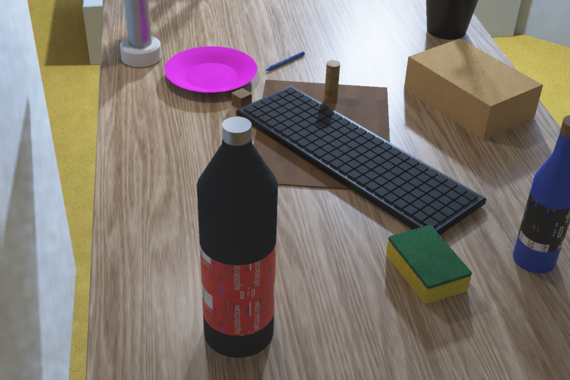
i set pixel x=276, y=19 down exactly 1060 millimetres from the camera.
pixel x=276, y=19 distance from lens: 1060 millimetres
